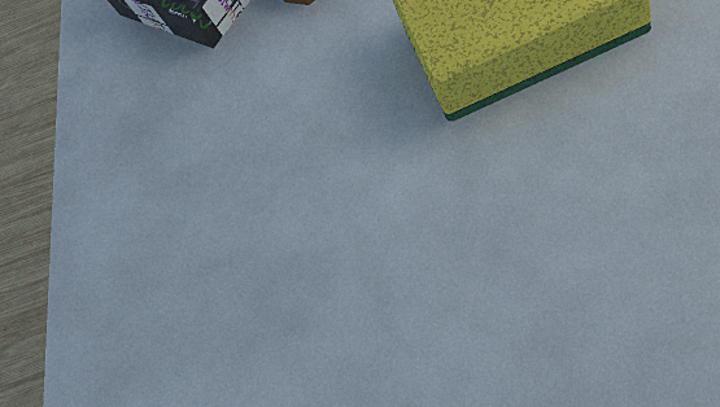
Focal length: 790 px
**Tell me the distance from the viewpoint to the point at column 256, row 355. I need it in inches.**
roughly 15.2 in

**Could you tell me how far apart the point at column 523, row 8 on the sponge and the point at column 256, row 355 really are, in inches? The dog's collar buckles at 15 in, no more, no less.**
roughly 8.4 in

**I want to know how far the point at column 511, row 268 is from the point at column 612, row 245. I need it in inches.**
roughly 1.8 in

